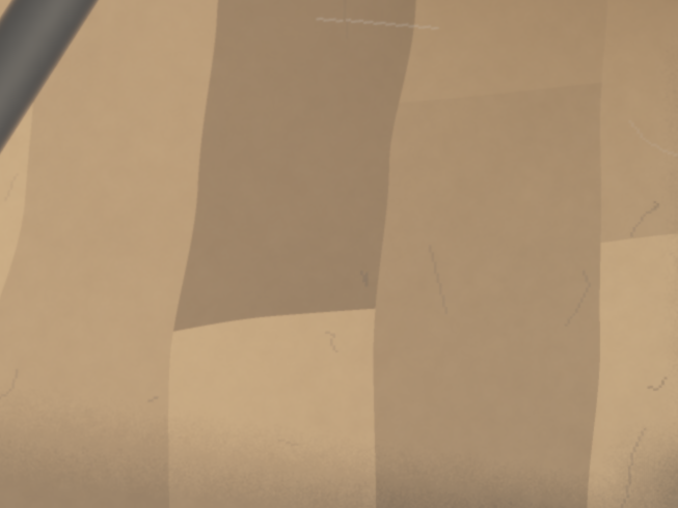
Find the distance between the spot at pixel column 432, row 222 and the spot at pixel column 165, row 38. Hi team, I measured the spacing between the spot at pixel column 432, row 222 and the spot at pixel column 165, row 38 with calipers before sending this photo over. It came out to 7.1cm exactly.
7.1cm.

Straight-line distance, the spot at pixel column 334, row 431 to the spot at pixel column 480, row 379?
About 2.8cm.

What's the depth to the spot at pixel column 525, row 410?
About 47.1cm.

